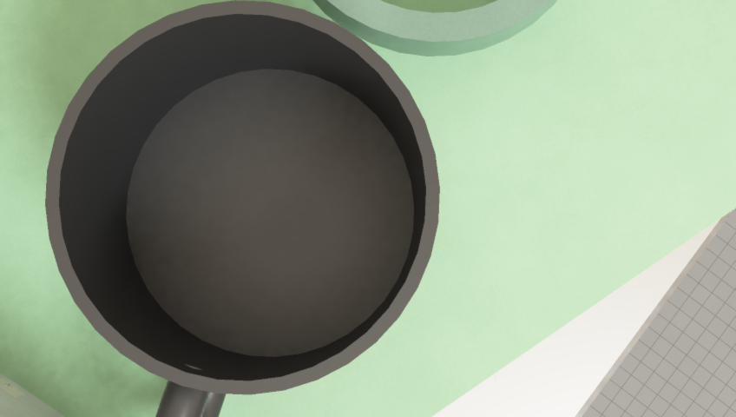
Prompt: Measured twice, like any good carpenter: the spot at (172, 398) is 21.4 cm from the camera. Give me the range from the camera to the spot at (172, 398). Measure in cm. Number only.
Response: 21.4

